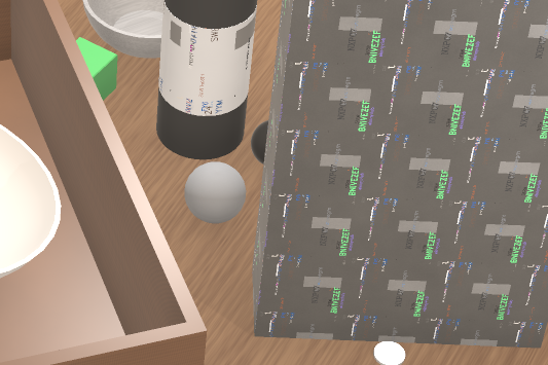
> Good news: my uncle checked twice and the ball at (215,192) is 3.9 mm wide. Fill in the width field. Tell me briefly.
It looks closer to 3.9 centimetres, so I'd double-check that 3.9 mm.
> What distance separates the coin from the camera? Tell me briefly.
The coin sits about 124.4 centimetres away.
